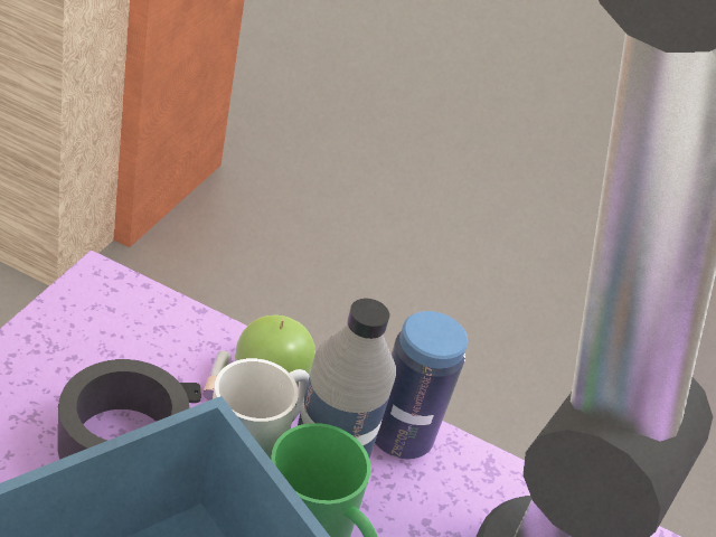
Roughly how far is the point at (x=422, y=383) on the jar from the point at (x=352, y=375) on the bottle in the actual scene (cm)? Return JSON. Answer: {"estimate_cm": 9}
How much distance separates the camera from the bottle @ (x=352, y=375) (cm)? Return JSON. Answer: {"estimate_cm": 82}
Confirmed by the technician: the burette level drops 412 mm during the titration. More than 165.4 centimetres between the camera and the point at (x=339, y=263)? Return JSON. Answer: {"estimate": true}
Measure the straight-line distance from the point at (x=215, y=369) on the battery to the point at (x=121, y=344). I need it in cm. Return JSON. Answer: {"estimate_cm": 9.3}
